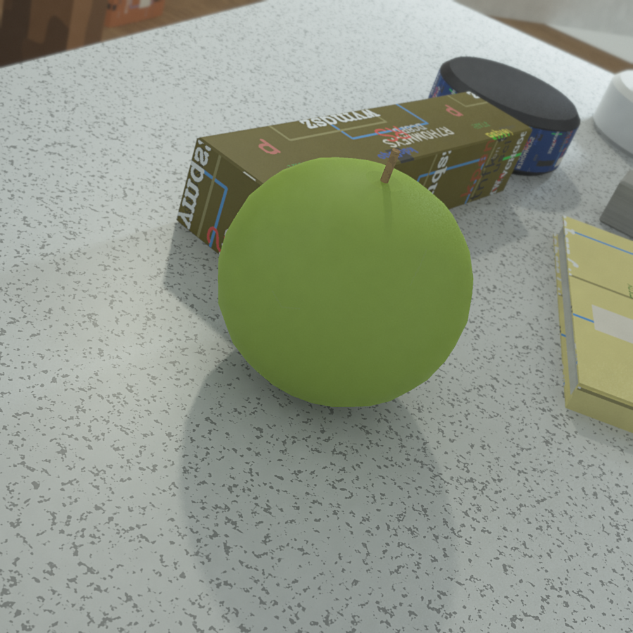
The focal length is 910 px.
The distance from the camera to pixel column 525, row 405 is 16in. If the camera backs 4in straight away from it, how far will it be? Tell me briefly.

That comes to 20in.

